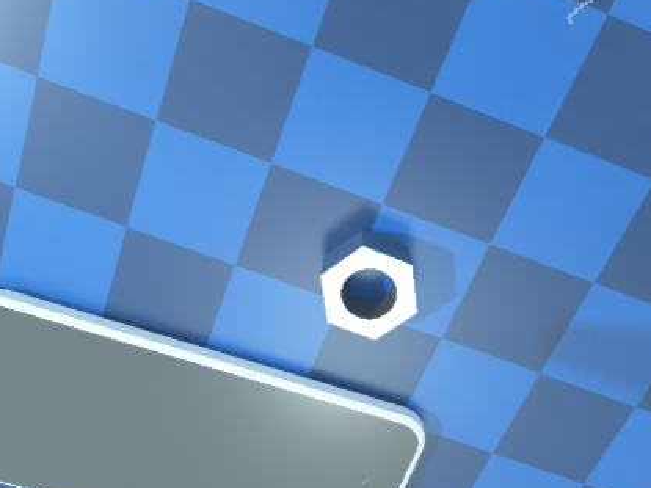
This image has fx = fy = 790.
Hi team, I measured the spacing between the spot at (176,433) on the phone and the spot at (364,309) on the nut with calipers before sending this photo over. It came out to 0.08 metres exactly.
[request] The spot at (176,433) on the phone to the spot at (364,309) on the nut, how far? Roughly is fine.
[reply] No need to estimate: it's 0.08 metres.
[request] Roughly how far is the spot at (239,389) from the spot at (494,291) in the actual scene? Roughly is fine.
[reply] It comes to 0.09 metres.
